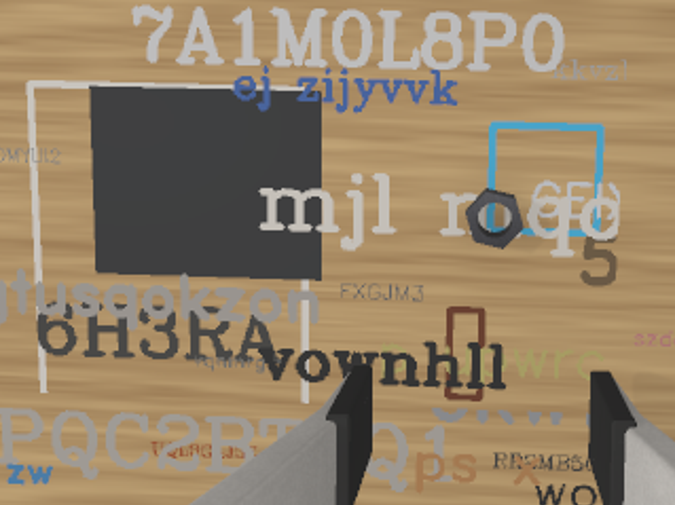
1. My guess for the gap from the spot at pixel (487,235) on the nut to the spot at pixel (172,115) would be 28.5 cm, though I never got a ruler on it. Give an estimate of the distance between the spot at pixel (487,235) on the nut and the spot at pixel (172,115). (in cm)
I'd say 12.9 cm.
